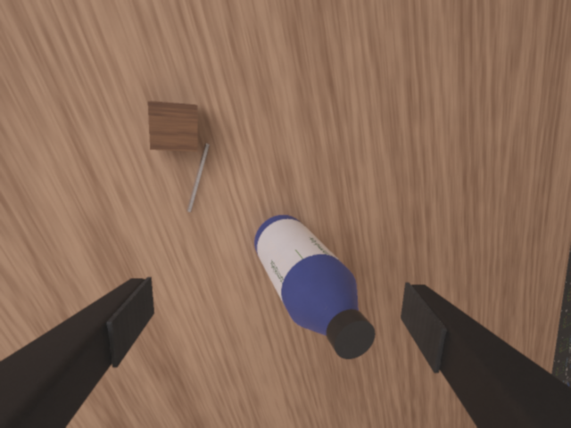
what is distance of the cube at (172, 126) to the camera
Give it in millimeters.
263 mm
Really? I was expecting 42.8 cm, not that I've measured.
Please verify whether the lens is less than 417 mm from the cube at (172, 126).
Yes
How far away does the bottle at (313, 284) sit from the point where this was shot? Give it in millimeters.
240 mm
